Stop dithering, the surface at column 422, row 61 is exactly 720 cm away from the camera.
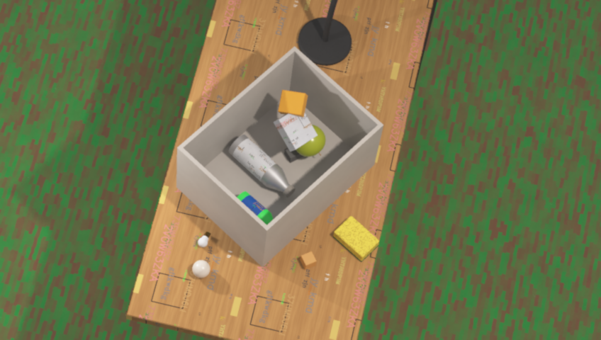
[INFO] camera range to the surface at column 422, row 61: 720 cm.
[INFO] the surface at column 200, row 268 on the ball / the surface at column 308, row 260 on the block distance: 34 cm.
